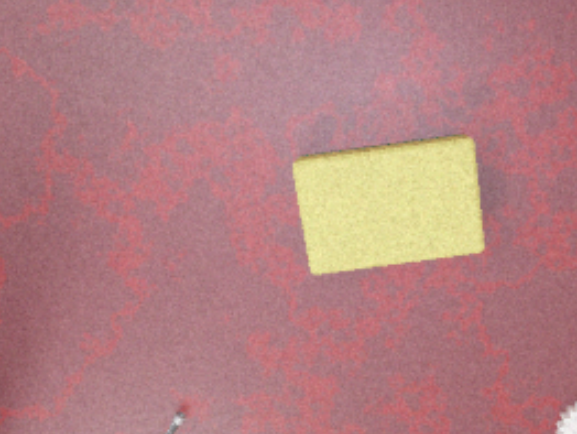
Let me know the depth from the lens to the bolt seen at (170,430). I'd say 43.8 cm.
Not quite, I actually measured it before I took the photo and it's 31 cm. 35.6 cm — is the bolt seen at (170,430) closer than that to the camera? Yes.
